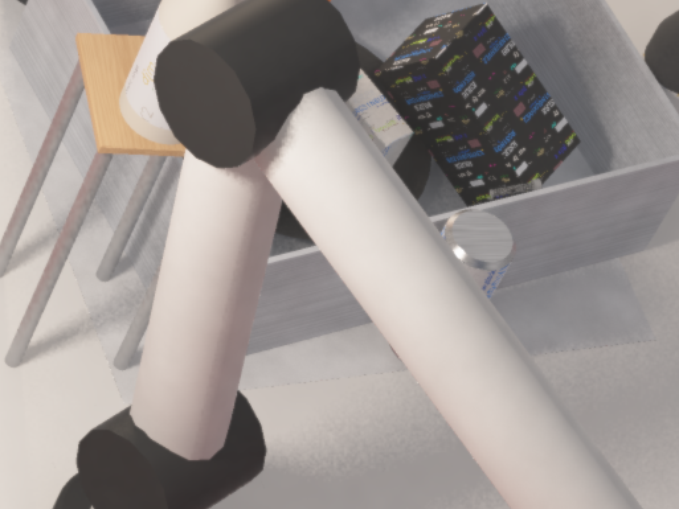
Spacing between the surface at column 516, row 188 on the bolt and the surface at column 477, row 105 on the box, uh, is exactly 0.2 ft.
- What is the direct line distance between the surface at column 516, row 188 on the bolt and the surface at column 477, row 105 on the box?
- 0.2 ft
